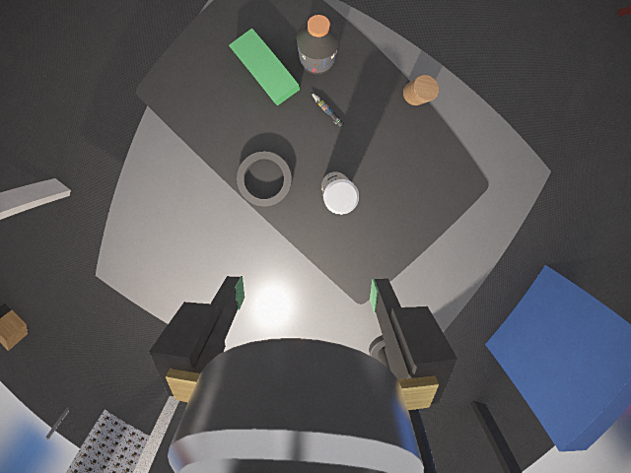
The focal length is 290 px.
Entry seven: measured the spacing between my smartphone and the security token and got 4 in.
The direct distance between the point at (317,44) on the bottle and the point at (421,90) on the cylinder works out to 8 in.
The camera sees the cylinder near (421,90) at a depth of 17 in.
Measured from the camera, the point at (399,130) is 20 in away.
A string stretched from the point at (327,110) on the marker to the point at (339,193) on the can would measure 7 in.
